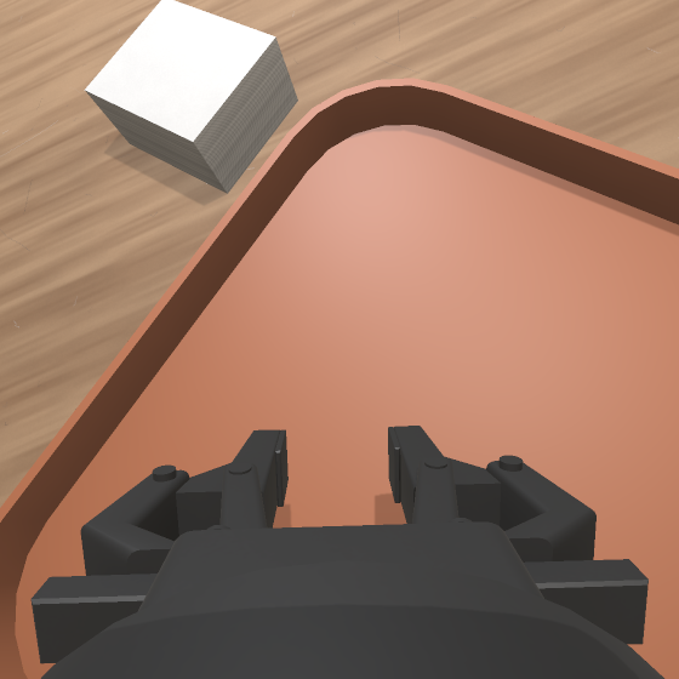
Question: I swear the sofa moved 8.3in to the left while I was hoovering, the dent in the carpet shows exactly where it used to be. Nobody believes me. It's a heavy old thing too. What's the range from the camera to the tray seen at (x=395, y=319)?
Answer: 7.6in

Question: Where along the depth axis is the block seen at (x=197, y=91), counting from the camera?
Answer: 8.2in

